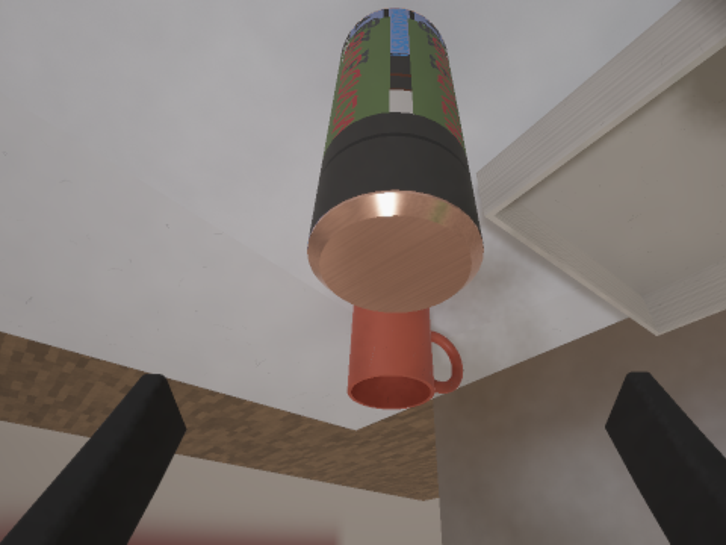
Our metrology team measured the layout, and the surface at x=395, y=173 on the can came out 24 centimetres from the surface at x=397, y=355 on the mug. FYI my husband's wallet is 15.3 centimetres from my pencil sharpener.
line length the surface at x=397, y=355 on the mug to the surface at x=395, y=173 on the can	24 centimetres
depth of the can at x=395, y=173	12.2 centimetres
